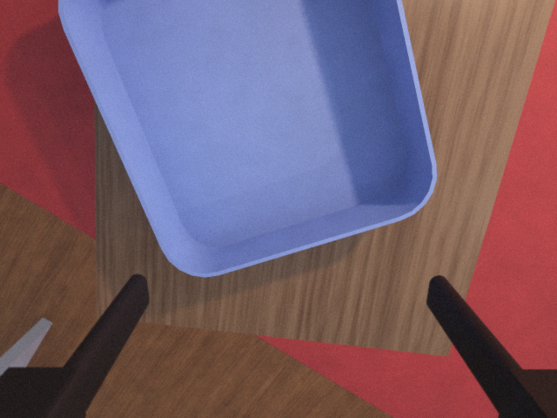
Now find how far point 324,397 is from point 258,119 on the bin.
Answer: 1297 millimetres
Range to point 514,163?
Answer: 378 millimetres
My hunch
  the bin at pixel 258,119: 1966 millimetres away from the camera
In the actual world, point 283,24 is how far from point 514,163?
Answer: 261 millimetres
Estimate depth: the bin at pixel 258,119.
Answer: 363 millimetres
